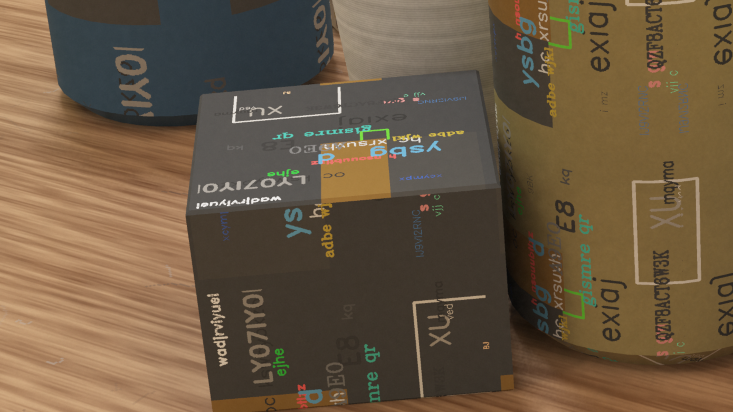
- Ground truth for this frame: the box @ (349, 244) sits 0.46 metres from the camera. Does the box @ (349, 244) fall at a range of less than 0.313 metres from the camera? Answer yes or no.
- no
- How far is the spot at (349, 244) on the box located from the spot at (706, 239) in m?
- approximately 0.078 metres
